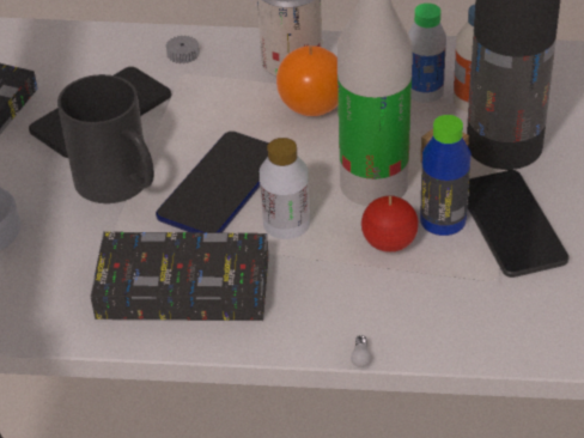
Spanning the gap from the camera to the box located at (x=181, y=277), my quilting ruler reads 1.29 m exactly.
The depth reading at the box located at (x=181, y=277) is 1.29 m.
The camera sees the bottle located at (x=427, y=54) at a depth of 1.47 m.
